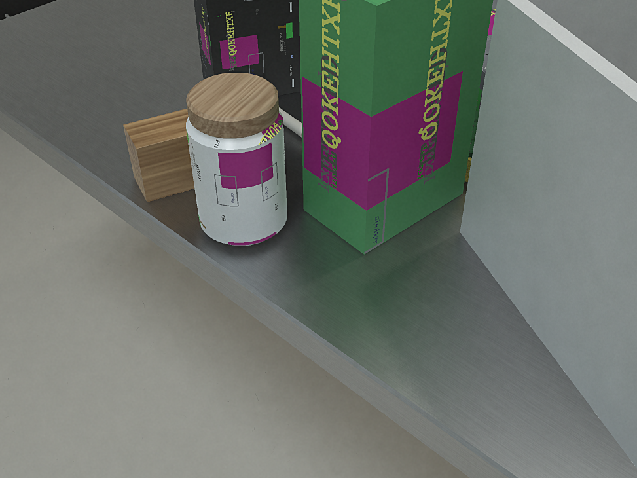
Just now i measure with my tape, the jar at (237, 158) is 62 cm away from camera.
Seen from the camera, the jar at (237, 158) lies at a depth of 62 cm.
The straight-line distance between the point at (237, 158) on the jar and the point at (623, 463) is 37.1 cm.
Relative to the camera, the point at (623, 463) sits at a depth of 52.5 cm.
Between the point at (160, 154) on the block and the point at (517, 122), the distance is 33.7 cm.
